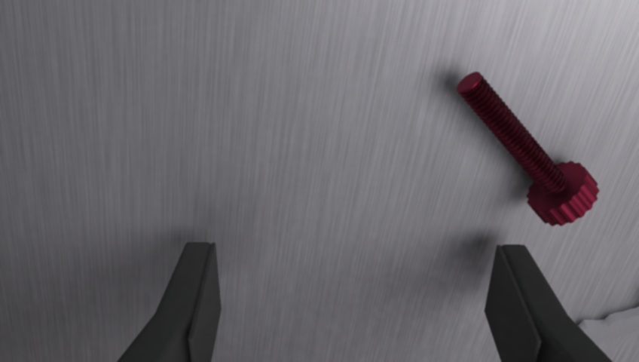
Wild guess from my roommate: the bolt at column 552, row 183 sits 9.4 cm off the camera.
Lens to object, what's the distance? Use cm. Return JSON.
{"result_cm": 13.5}

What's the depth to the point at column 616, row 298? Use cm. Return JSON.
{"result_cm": 16.5}

